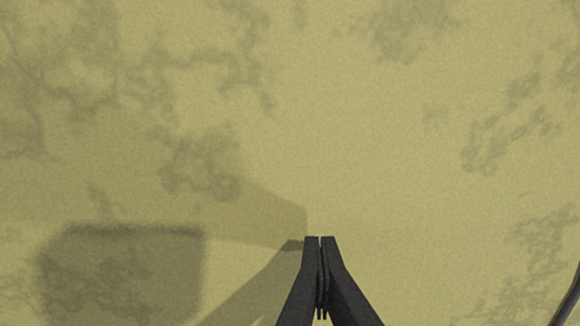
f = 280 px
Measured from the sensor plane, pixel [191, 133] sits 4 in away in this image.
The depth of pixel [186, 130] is 4 in.
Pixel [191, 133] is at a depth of 4 in.
